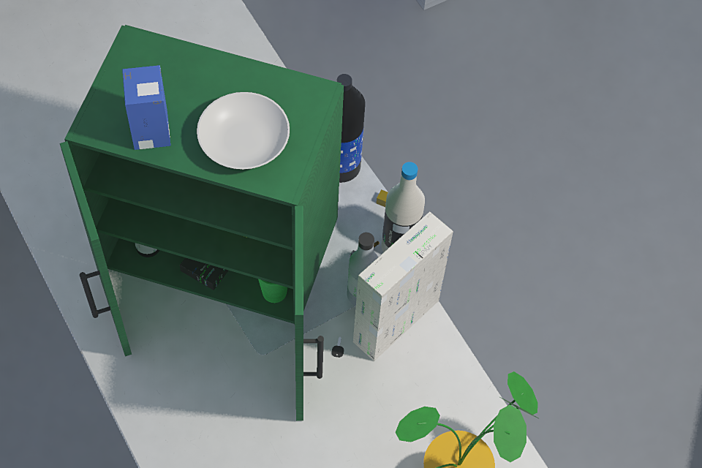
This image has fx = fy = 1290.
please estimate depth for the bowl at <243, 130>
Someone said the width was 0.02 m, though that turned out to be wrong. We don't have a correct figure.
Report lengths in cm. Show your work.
Actual size ≈ 15.8 cm
Opposite edges: (197, 130), (289, 130)
Apparent size = 289 − 197 = 92 px
Distance = focal length × actual size / apparent size = 1290 × 15.8 / 92 = 221.5 cm
